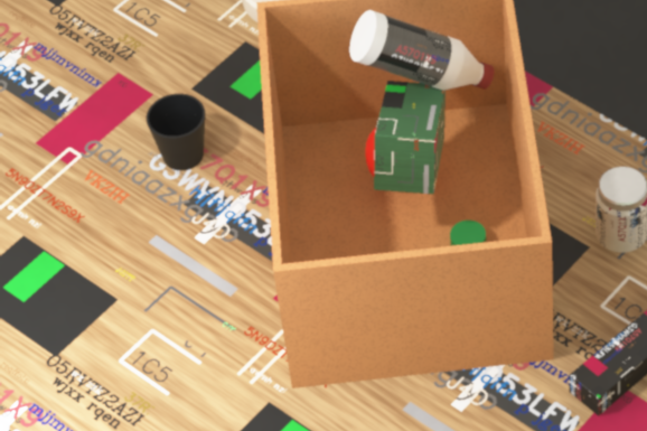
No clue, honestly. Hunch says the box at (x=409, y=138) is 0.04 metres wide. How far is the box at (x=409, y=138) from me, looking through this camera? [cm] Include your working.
True size: about 8.1 cm
Edge pixels: (375, 134), (443, 139)
Size in the image = sqrt((443 - 375)^2 + (139 - 134)^2) = 68 px
Focal length: about 2390 px
Distance from the camera = focal length * true size / size in the image = 2390 * 8.1 / 68 = 284.7 cm
